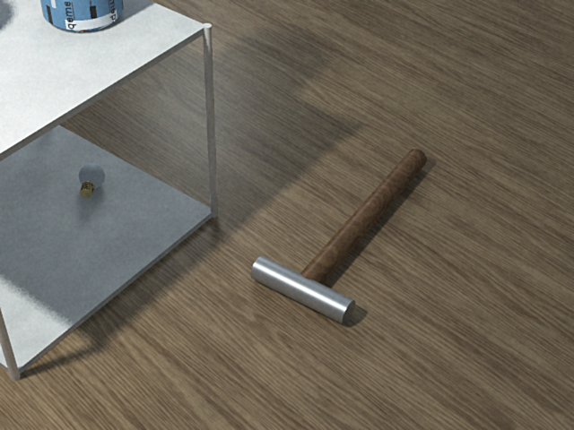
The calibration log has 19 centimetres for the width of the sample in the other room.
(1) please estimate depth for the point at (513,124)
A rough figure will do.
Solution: 115 centimetres.
